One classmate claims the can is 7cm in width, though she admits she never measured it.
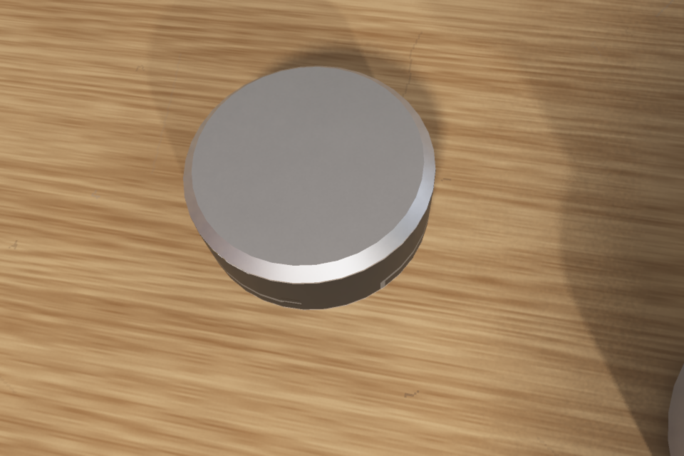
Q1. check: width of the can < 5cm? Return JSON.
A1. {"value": false}

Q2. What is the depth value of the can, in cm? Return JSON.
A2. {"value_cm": 19}

